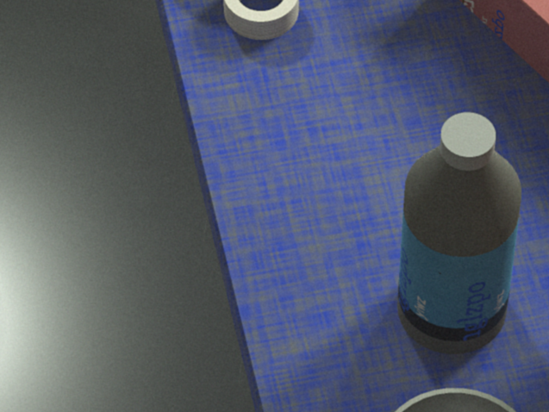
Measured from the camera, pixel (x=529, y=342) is 1.53 meters away.
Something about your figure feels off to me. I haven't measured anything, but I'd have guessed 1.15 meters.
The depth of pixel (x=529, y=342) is 1.53 meters.
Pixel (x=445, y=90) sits 1.64 meters from the camera.
